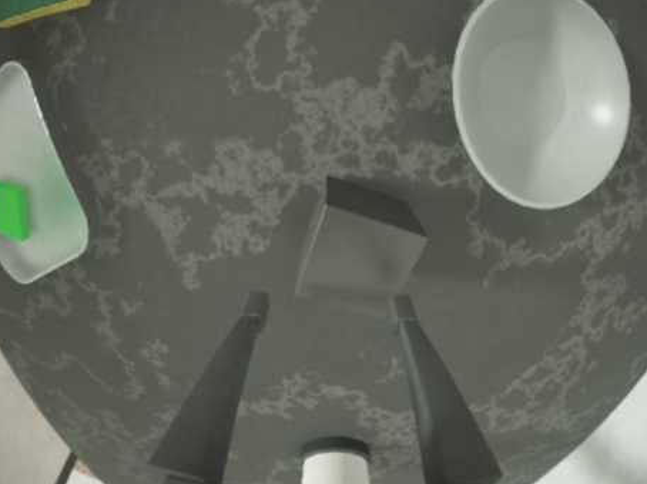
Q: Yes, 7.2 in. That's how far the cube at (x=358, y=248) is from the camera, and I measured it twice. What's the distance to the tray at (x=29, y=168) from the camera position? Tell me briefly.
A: The camera sees the tray at (x=29, y=168) at a depth of 8.5 in.
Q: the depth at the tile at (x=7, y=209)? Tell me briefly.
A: The tile at (x=7, y=209) has a depth from the camera of 8.8 in.
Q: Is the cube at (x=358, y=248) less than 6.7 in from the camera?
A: No
